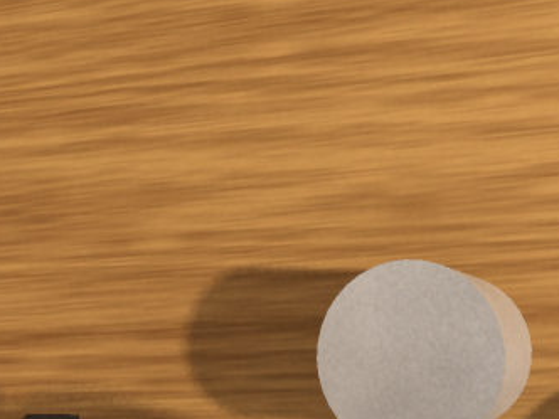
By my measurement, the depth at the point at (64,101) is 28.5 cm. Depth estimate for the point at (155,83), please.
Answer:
~27.4 cm
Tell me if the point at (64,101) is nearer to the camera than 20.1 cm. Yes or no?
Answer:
no
